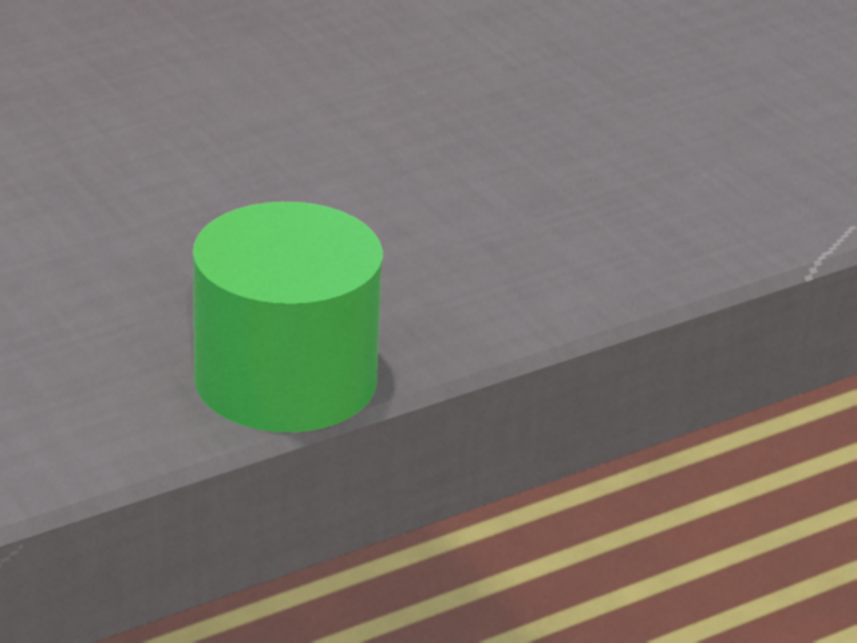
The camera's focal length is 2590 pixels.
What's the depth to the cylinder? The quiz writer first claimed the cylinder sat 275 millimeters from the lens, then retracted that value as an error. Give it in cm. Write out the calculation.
Physical size ≈ 3.0 cm
Edge pixels: (194, 317), (378, 317)
Size in pixels = 378 - 194 = 184 px
Depth = focal length * physical size / size in pixels = 2590 * 3.0 / 184 = 42.2 cm
